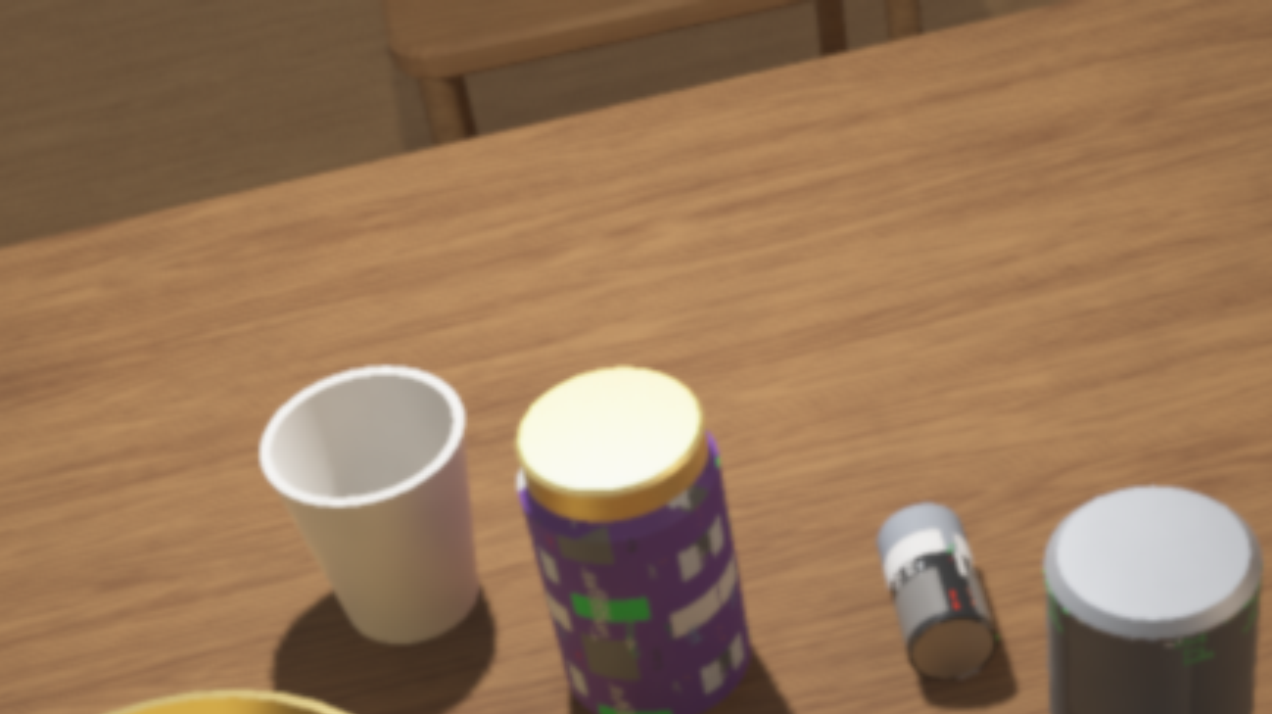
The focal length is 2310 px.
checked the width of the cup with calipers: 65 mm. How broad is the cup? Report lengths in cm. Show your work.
Actual span = 6.5 cm, as given
No estimate is needed, so the answer is 6.5 cm.
